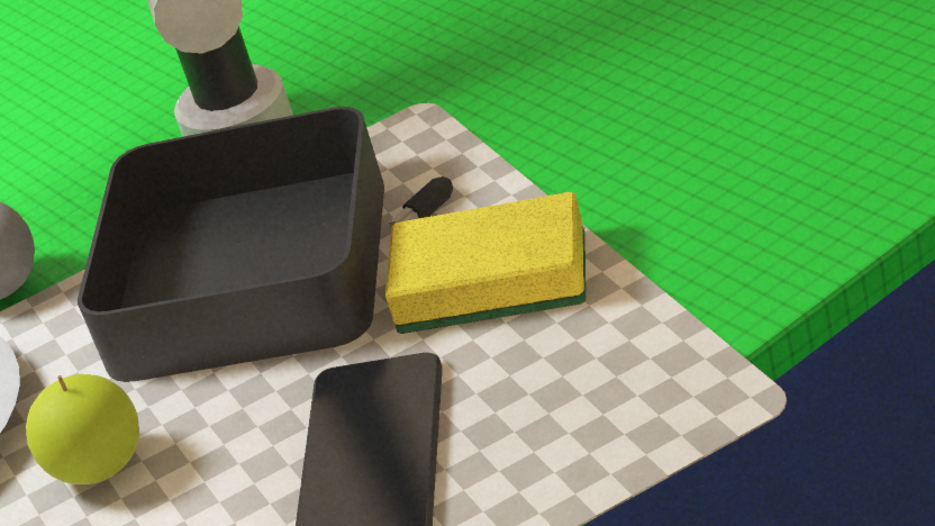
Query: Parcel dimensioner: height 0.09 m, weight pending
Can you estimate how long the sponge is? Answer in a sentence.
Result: It's about 0.12 m long.
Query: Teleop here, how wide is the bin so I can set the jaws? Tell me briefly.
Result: Maybe 0.19 m.
